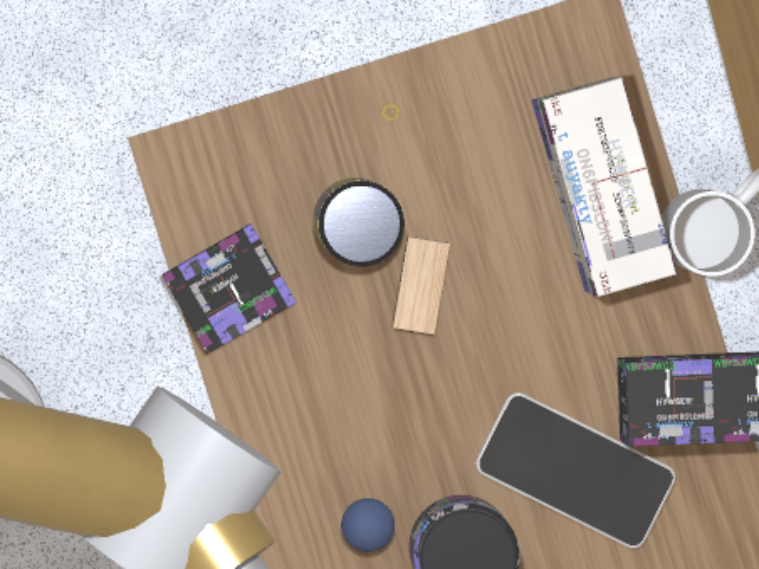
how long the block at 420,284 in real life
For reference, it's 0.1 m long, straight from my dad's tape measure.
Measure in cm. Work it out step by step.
True size ~ 10.0 cm (your figure)
There's nothing to calculate: the length is 10.0 cm.
